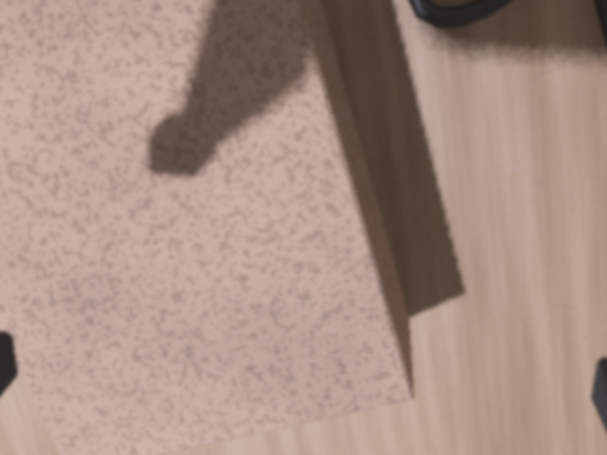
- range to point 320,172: 17 cm
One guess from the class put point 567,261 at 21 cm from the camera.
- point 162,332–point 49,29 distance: 7 cm
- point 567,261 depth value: 22 cm
